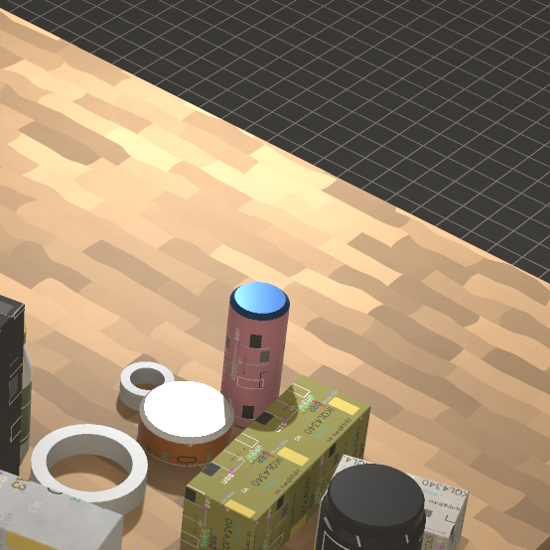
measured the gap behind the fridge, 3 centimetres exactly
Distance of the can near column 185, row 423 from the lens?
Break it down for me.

True span ≈ 8.4 cm
Edge pixels: (138, 423), (232, 423)
Span in pixels = 232 - 138 = 94 px
Focal length ≈ 2410 px
Depth = focal length · true span / span in pixels = 2410 · 8.4 / 94 = 215.4 cm
